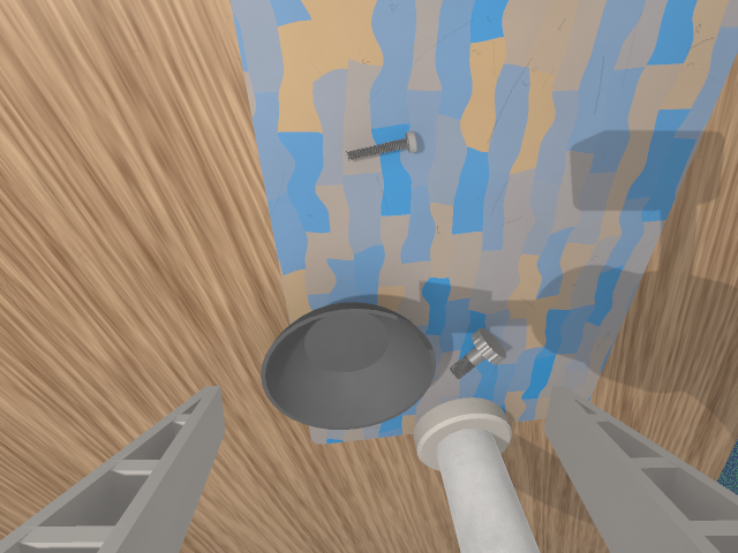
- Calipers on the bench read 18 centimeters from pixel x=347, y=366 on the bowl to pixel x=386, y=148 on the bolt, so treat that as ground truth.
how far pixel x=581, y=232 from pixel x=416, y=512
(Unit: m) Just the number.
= 0.385
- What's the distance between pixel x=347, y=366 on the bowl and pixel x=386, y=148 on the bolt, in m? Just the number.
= 0.18
